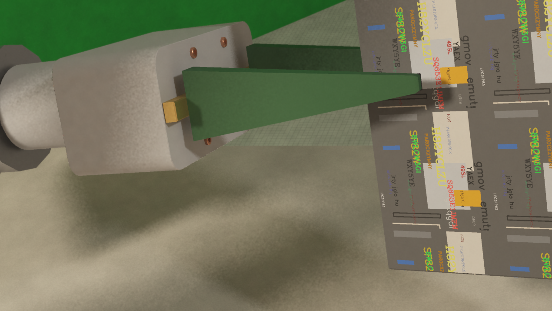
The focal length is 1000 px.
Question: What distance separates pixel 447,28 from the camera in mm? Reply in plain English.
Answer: The camera is separated from pixel 447,28 by 409 mm.

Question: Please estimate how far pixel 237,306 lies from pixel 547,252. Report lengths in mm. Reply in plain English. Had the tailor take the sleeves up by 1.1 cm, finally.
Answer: The vector from pixel 237,306 to pixel 547,252 has a length of 189 mm.

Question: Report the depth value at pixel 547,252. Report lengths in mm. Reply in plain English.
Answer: The distance from the camera to pixel 547,252 is 410 mm.

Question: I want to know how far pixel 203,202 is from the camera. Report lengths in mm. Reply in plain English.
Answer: The distance from the camera to pixel 203,202 is 630 mm.

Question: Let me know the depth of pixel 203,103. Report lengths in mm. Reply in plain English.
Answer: The distance from the camera to pixel 203,103 is 432 mm.

